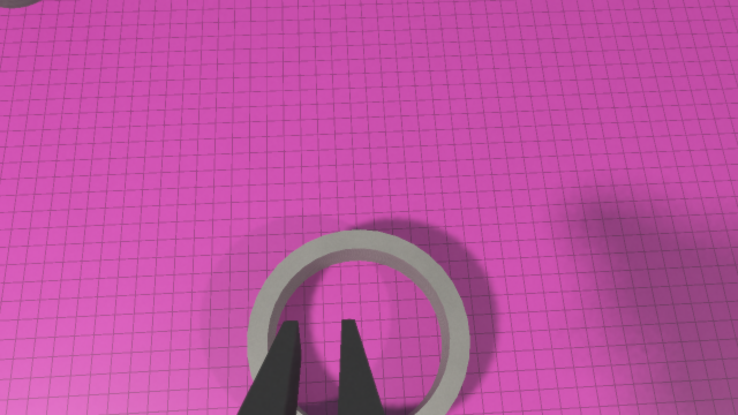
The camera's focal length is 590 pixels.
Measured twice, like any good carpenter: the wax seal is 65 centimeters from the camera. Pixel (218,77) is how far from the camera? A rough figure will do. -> 31 centimeters
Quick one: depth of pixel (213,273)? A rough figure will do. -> 28 centimeters
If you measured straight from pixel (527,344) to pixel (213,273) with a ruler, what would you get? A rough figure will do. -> 15 centimeters
